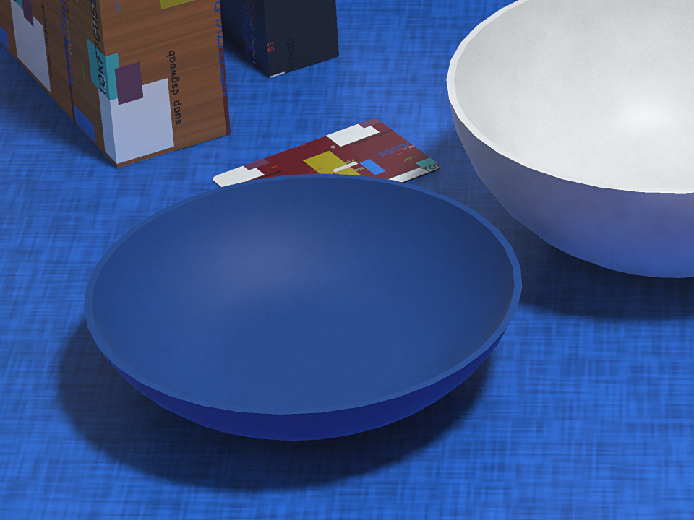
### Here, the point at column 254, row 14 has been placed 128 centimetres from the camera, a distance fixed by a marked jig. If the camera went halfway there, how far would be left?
64 centimetres

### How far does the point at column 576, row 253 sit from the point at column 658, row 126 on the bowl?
About 11 centimetres

